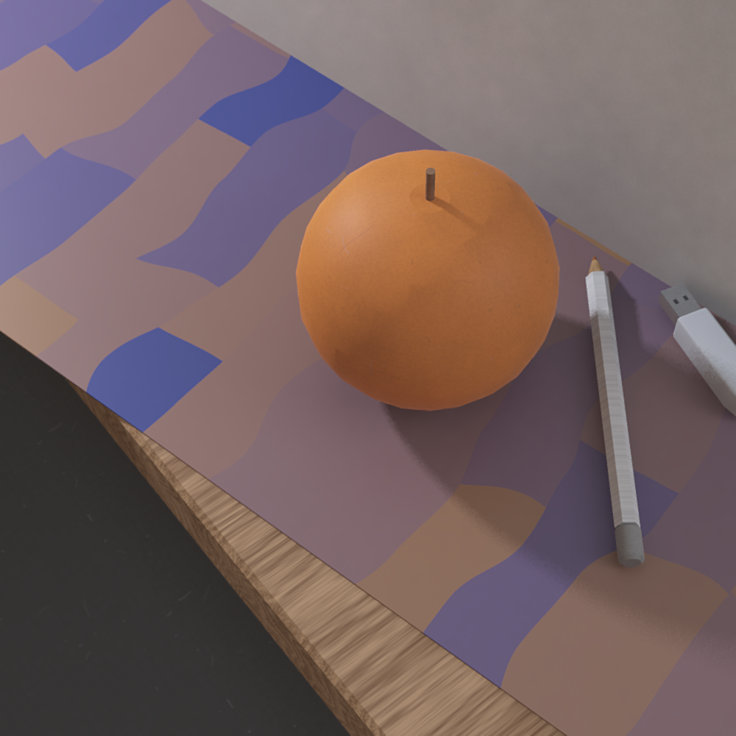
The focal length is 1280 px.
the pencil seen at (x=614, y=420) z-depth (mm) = 375
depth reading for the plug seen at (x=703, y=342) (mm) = 387
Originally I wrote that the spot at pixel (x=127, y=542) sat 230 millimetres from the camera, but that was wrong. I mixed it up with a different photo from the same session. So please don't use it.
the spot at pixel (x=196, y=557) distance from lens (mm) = 1294
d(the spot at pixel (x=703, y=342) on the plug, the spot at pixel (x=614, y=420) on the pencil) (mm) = 39
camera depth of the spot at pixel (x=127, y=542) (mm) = 1306
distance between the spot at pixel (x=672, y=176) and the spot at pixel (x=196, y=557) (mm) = 984
